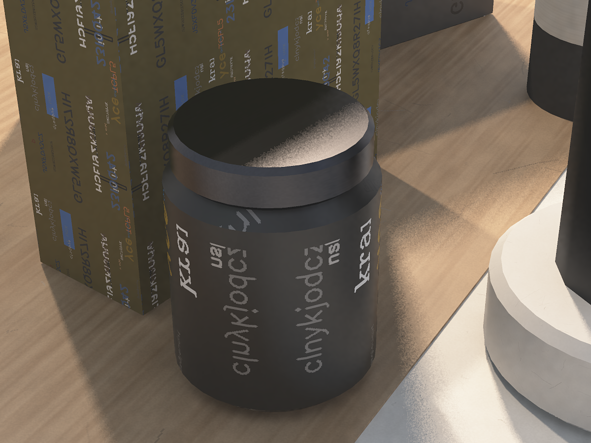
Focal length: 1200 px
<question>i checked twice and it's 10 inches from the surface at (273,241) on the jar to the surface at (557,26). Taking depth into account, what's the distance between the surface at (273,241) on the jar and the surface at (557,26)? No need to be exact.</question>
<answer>10 inches.</answer>
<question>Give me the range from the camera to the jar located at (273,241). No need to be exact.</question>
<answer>Around 14 inches.</answer>
